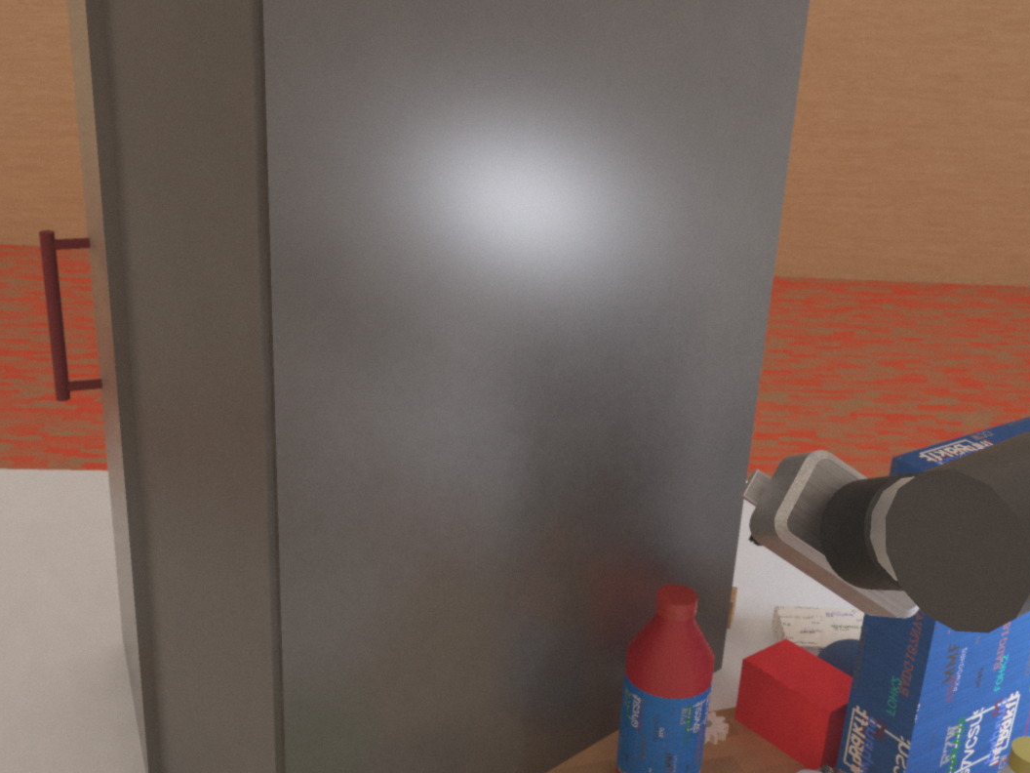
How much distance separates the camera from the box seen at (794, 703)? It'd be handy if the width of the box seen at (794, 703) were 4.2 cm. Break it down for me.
Real span ≈ 9.4 cm
Edge pixels: (741, 670), (842, 730)
Span in the image = √((842 − 741)² + (730 − 670)²) = 117 px
Focal length ≈ 1270 px
Depth = focal length × real span ÷ span in the image = 1270 × 9.4 ÷ 117 = 102.0 cm
